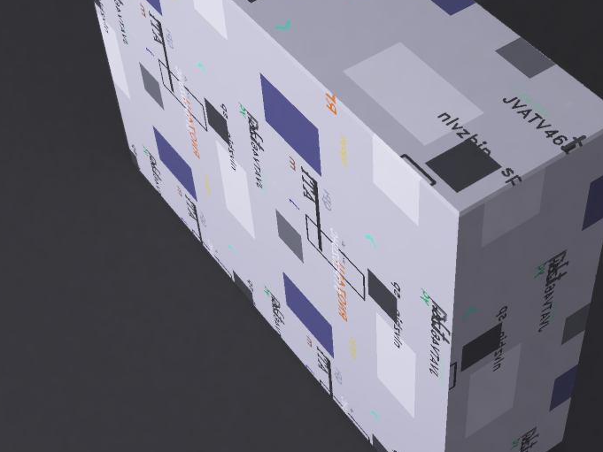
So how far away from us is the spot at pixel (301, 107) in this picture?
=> 33.3 cm
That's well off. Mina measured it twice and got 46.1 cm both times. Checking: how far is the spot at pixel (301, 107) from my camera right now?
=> 46.1 cm
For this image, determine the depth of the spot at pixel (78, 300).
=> 65.9 cm
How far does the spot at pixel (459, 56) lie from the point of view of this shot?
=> 44.3 cm
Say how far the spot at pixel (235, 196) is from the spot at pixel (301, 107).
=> 13.1 cm
